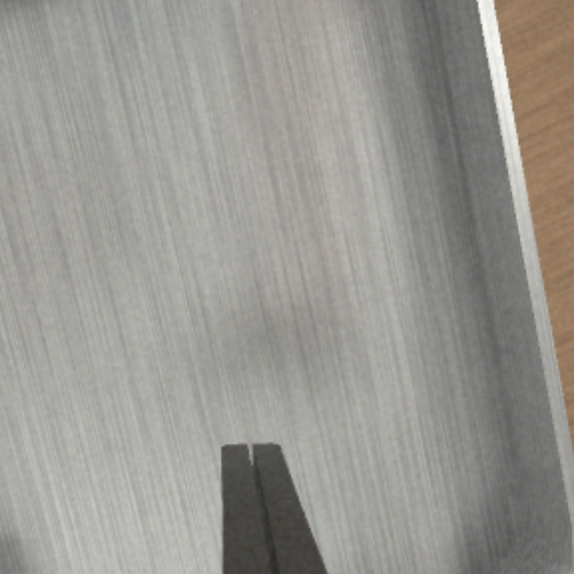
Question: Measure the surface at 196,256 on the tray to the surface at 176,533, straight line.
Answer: 4 inches

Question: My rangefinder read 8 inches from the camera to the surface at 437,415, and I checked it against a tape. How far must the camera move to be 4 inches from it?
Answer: 4 inches

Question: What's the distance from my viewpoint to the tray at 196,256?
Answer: 8 inches

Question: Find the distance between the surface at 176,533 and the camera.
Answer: 8 inches

